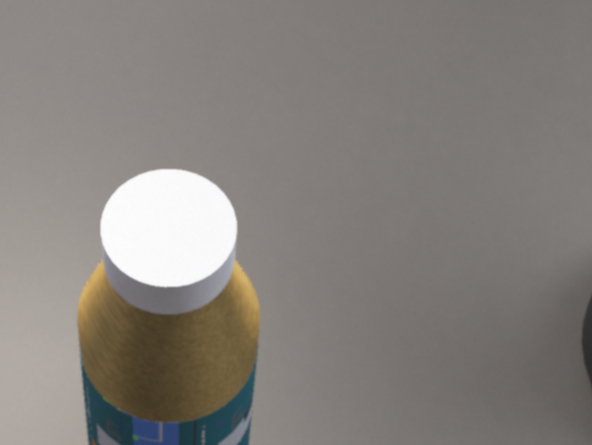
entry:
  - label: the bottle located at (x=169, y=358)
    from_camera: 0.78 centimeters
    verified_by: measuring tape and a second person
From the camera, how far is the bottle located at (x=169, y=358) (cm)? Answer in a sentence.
Roughly 40.2 centimeters. The 0.78 centimeters figure must have the wrong number or unit.

